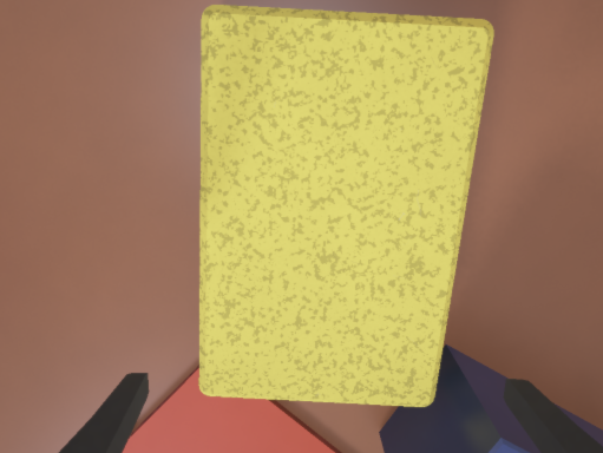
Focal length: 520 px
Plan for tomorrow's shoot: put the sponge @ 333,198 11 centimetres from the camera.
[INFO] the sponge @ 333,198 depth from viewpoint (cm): 12.8
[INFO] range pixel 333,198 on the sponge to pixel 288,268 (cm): 2.1
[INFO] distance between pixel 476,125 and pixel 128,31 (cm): 9.4
